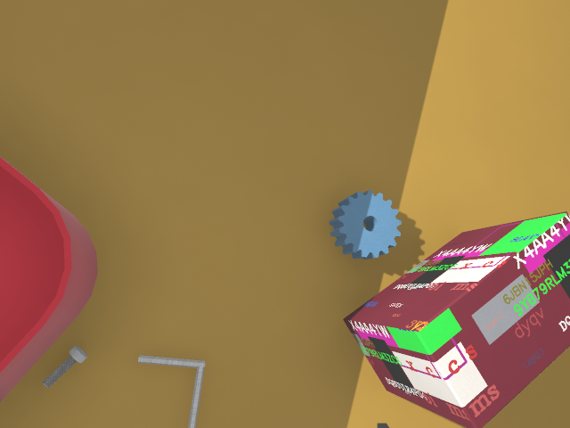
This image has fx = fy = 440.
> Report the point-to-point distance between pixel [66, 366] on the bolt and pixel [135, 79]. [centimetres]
That's roughly 14.1 centimeters.
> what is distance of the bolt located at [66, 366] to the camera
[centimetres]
It's roughly 19.4 centimeters from the lens.
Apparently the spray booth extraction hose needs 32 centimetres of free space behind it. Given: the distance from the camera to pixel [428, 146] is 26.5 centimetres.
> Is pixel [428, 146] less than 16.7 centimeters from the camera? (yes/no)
no
